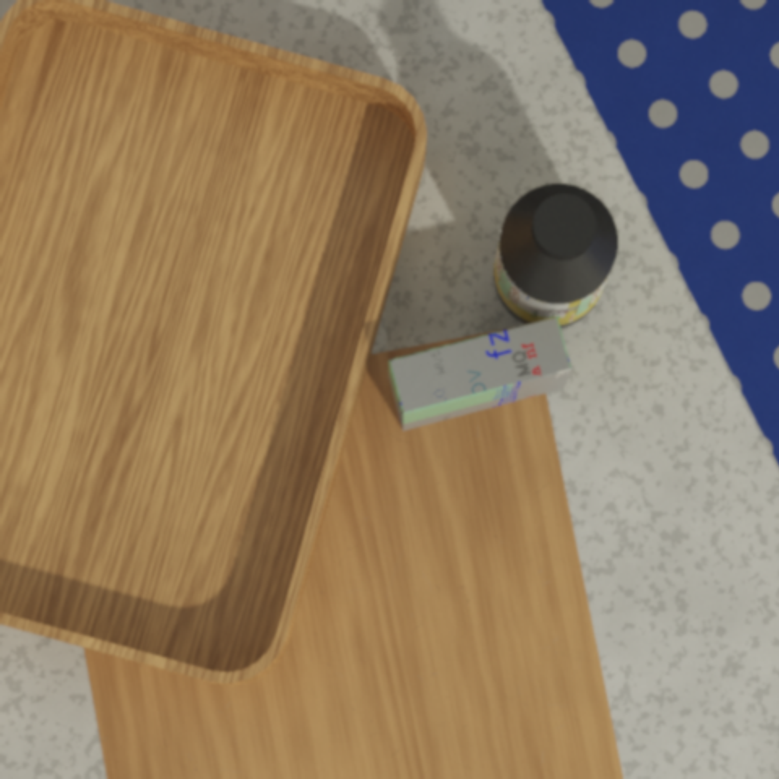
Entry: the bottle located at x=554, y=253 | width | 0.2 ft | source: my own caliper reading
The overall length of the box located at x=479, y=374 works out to 0.3 ft.
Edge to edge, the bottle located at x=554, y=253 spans 0.2 ft.
